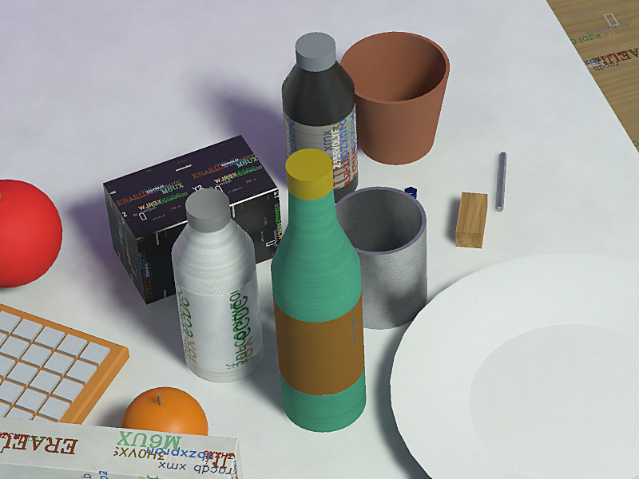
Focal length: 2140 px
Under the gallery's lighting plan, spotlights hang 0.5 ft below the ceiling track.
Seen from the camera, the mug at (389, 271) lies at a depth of 5 ft.
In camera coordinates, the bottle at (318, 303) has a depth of 5 ft.
